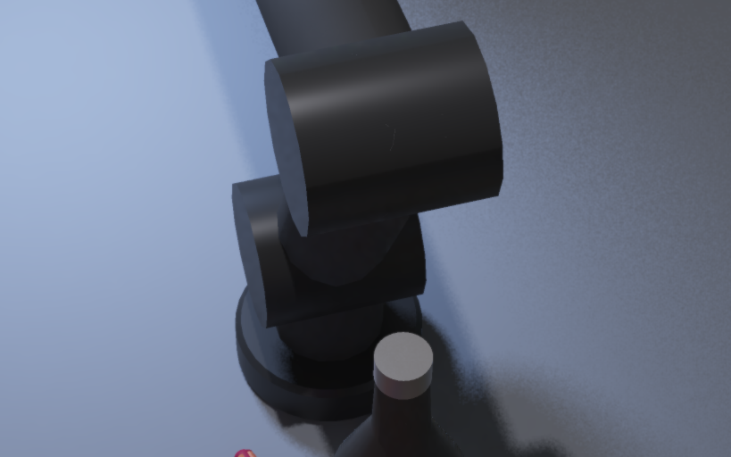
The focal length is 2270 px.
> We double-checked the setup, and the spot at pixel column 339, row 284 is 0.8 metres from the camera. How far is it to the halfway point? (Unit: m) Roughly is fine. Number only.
0.4
